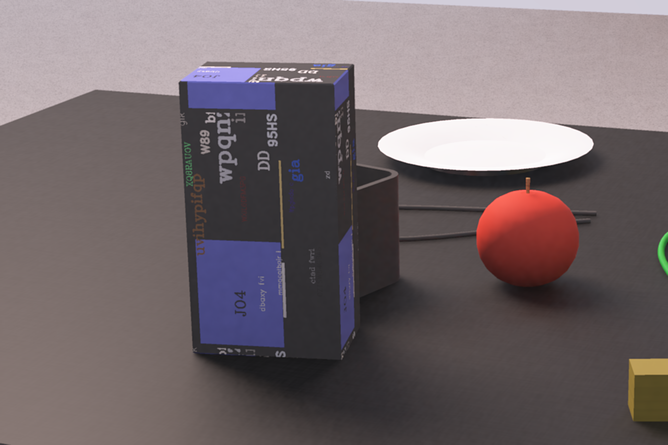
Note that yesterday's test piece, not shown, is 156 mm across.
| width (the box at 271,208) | 106 mm. |
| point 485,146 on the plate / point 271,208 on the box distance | 531 mm. |
